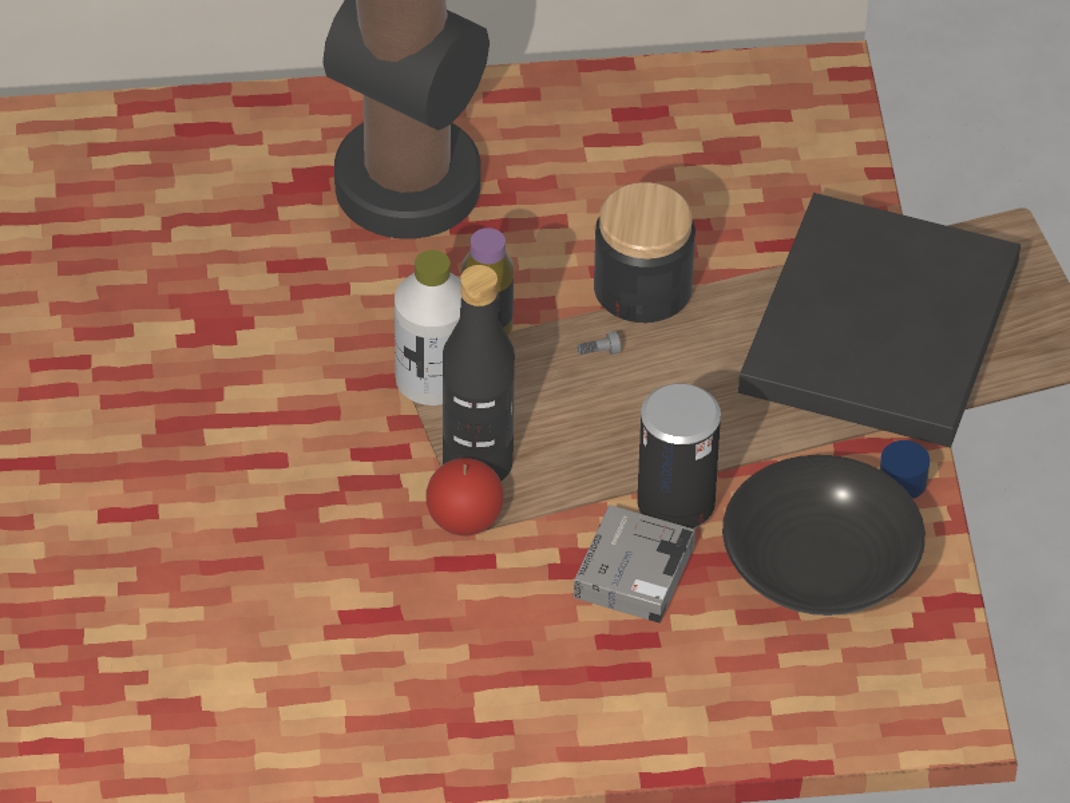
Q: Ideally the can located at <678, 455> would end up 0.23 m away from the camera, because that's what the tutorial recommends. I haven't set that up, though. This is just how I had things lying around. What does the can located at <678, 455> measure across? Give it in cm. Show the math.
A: Depth ~ 409.5 cm
Edge pixels: (640, 452), (717, 457)
Size in pixels = sqrt((717 - 640)**2 + (457 - 452)**2) = 77 px
Focal length ~ 4930 px
Real size = depth * size in pixels / focal length = 409.5 * 77 / 4930 = 6.4 cm
